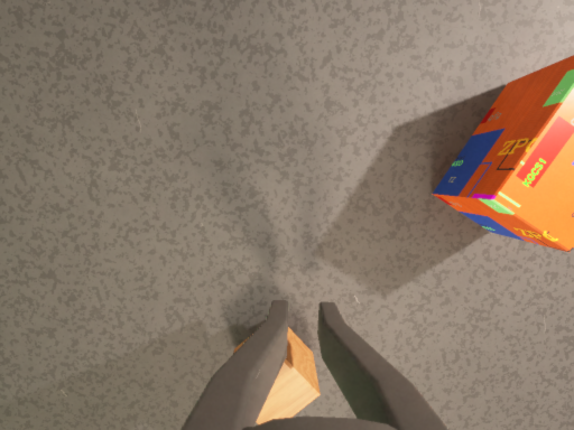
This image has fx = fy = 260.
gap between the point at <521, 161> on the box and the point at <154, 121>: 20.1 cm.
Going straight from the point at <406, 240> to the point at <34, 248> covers 25 cm.
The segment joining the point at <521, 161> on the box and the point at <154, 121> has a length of 20.1 cm.
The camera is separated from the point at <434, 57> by 16.4 cm.
